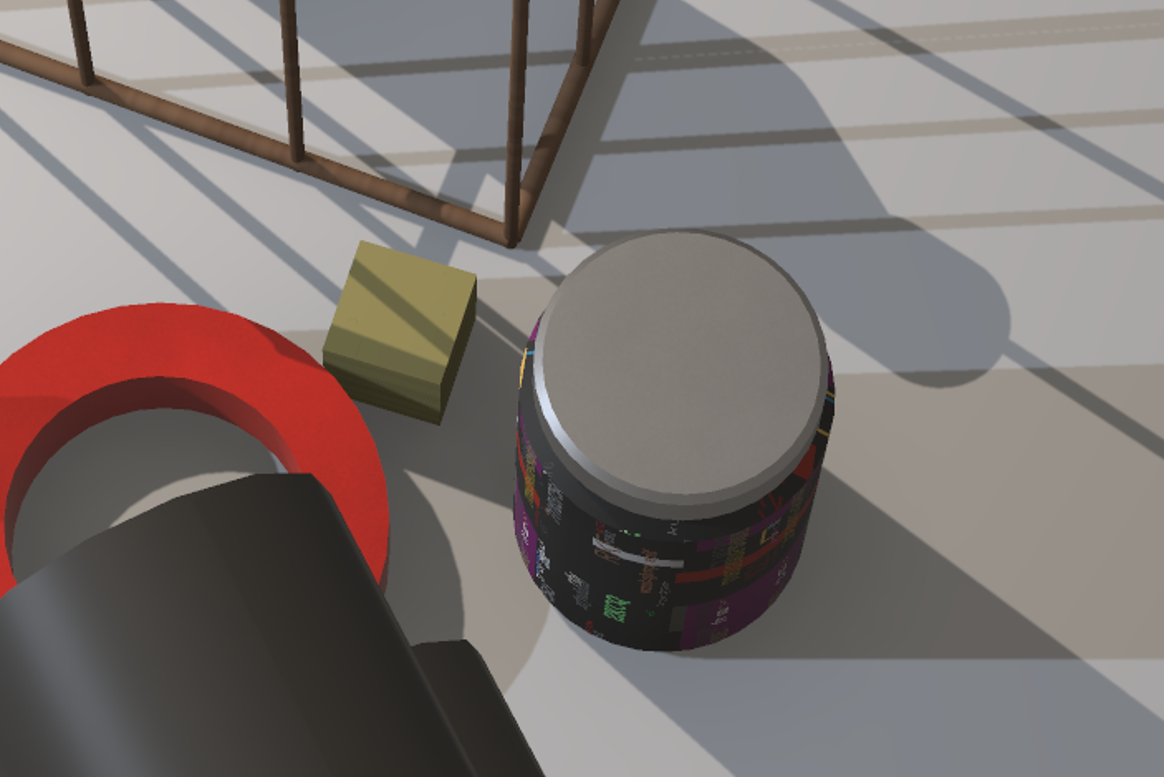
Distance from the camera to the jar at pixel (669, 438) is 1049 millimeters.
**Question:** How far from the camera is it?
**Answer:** 1049 millimeters.

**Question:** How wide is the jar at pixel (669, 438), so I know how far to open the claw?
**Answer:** 72 millimeters.

